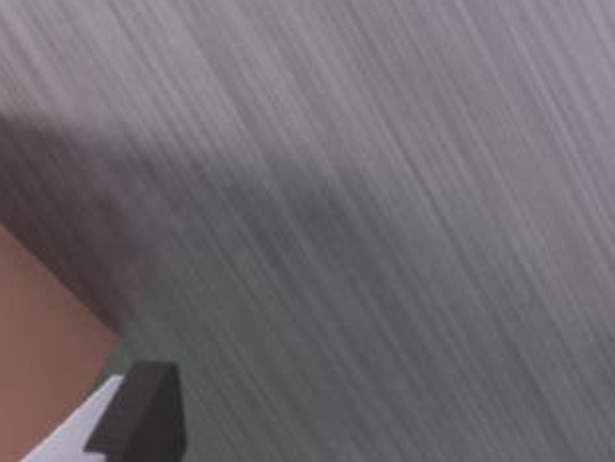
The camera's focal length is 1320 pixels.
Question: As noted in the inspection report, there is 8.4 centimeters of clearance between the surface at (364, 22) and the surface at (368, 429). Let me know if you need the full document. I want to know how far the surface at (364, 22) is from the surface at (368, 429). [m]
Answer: The 3D distance between the surface at (364, 22) and the surface at (368, 429) comes to 0.084m.

